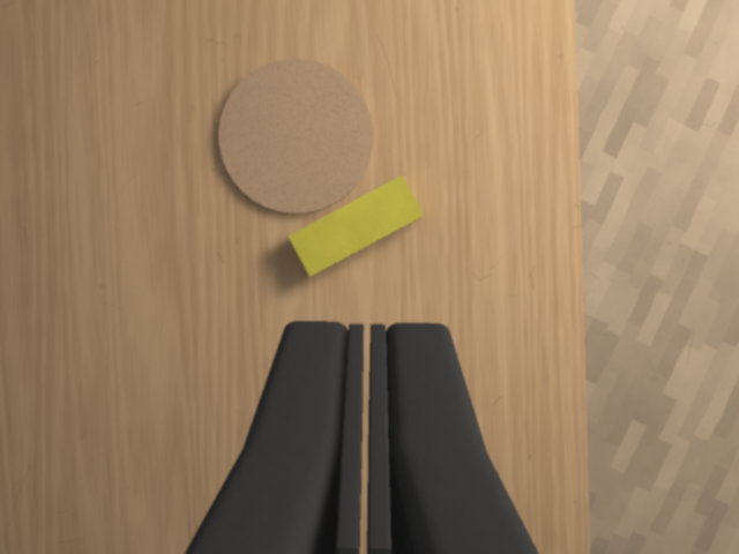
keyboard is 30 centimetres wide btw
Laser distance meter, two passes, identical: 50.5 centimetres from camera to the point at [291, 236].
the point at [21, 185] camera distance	51.9 centimetres
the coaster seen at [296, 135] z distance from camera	51.8 centimetres
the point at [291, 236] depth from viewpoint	50.5 centimetres
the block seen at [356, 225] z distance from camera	50.6 centimetres
